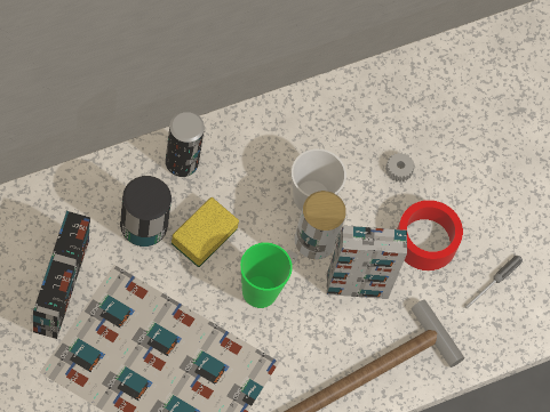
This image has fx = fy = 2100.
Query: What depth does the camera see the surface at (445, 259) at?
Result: About 3.26 metres
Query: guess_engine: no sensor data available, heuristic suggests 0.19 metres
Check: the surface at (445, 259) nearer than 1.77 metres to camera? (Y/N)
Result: N
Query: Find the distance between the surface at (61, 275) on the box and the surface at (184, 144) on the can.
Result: About 0.28 metres
